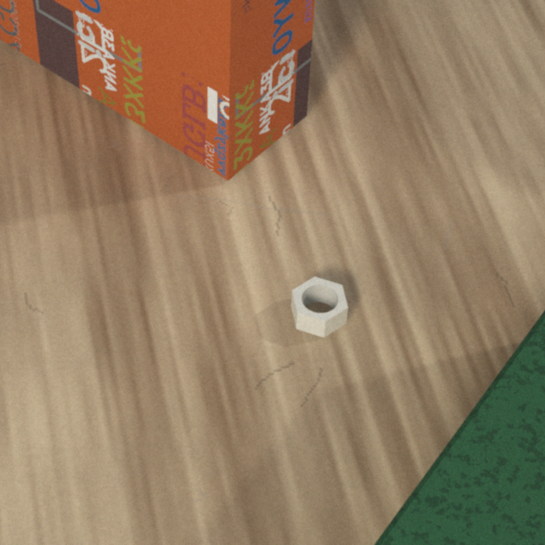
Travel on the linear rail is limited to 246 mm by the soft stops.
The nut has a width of 11 mm.
